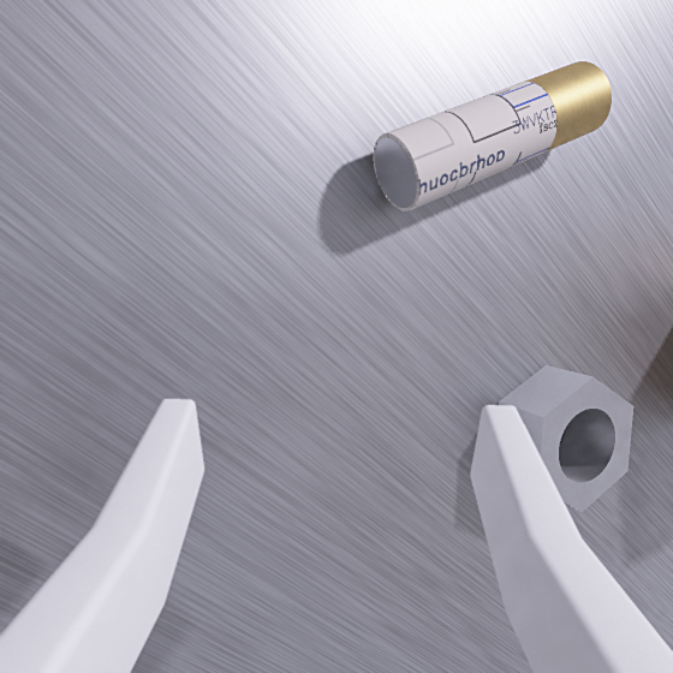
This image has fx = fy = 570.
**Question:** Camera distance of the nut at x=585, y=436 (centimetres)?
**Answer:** That's 19.7 cm.

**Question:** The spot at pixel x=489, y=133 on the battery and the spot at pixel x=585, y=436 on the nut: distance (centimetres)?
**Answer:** I'd say 10.9 cm.

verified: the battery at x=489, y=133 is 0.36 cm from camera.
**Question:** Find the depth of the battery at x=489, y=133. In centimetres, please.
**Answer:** 0.36 cm can't be right. It looks like about 15 cm.

